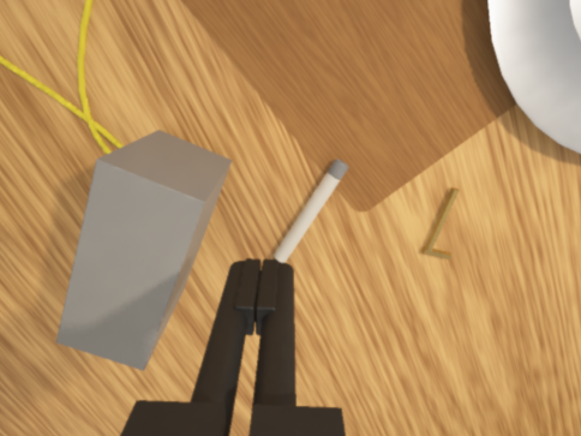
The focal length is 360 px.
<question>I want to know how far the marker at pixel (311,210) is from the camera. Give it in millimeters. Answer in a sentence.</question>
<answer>It's 282 millimeters away.</answer>
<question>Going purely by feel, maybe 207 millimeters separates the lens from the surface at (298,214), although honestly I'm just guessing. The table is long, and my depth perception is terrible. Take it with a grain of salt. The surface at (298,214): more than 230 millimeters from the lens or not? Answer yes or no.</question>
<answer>Yes.</answer>
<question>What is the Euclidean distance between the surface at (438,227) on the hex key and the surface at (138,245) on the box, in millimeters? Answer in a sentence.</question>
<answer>I'd say 224 millimeters.</answer>
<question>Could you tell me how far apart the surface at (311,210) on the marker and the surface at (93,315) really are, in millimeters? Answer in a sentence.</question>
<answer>My estimate is 164 millimeters.</answer>
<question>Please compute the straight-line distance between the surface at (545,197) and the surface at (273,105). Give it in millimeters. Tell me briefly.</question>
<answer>Straight line: 225 millimeters.</answer>
